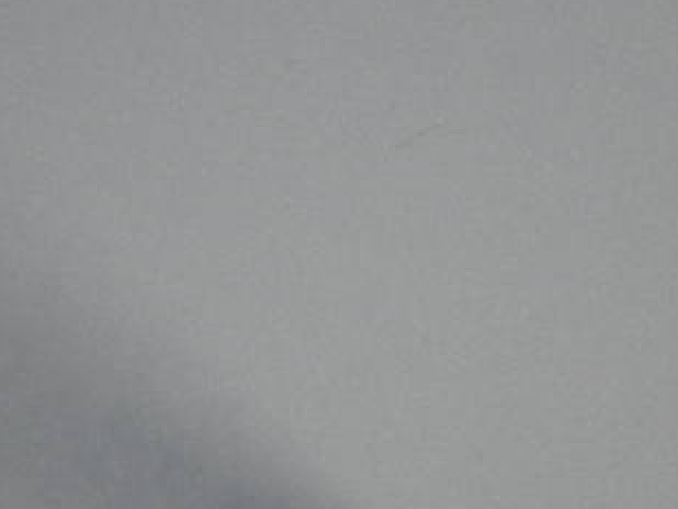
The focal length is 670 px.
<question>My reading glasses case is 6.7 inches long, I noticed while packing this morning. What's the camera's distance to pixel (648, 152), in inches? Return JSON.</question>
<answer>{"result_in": 7}</answer>
